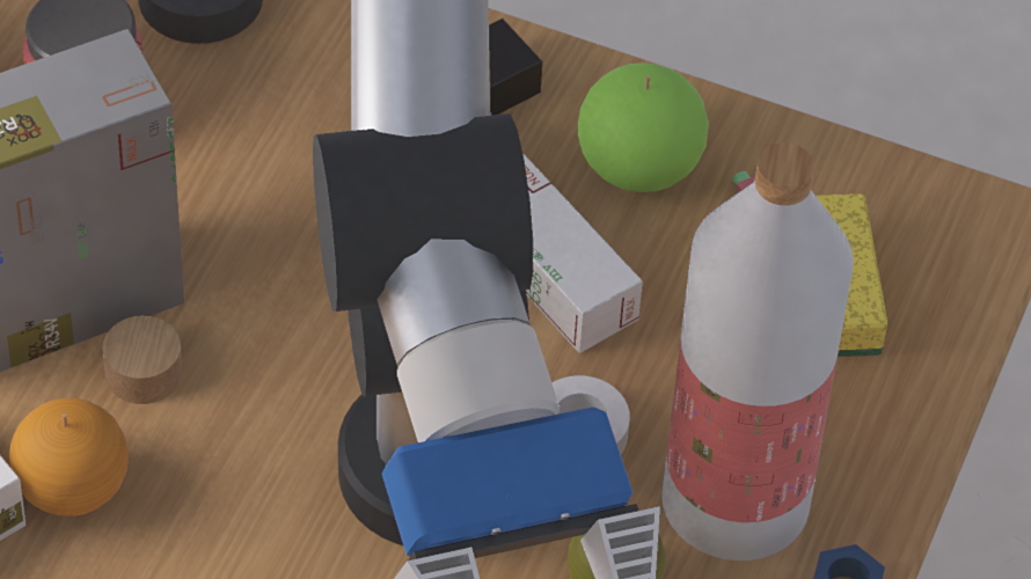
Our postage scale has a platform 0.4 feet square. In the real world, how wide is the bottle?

0.3 feet

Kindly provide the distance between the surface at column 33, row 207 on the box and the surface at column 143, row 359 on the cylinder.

0.4 feet

